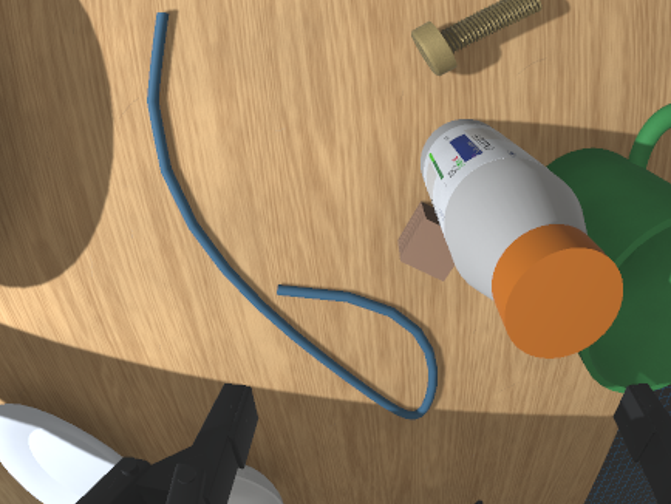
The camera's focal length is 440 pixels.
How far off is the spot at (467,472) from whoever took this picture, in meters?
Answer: I'd say 0.303 m.
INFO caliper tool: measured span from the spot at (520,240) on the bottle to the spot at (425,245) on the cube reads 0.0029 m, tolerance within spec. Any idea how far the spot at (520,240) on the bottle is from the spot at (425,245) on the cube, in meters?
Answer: Roughly 0.1 m. The 0.0029 m figure must have the wrong number or unit.
